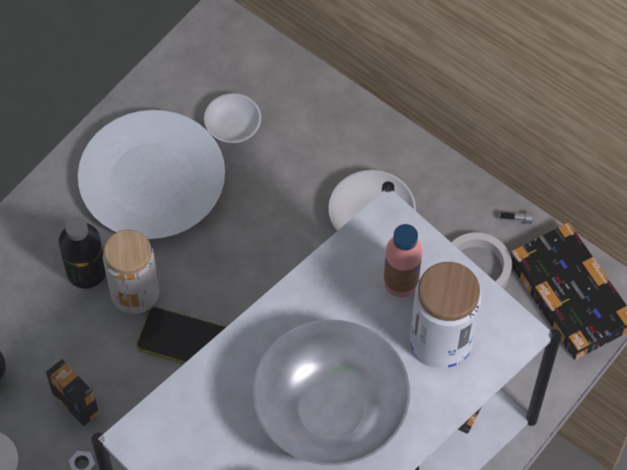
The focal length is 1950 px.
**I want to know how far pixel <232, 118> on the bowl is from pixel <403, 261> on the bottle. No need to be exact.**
~0.6 m.

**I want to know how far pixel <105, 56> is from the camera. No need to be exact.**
~4 m.

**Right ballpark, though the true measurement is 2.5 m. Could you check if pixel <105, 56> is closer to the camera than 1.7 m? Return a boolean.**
False

